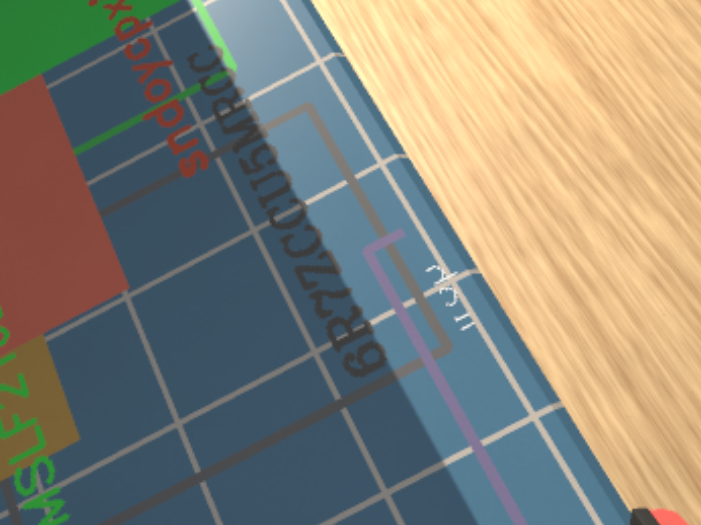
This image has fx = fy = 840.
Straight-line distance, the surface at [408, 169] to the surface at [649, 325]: 0.674 meters.
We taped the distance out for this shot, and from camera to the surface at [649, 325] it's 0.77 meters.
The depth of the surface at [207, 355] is 0.142 meters.
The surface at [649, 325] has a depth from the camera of 0.77 meters.
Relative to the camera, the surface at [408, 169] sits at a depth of 0.15 meters.
